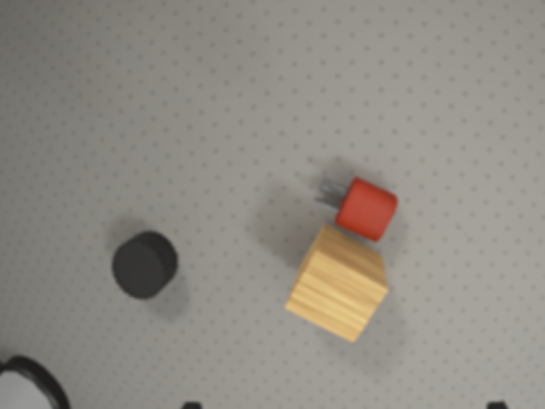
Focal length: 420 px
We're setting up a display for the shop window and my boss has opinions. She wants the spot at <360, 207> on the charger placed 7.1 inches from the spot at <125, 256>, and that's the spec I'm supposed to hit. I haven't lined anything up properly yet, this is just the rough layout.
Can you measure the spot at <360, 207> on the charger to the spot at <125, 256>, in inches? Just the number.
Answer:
6.1
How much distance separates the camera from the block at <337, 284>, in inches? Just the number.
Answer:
8.3
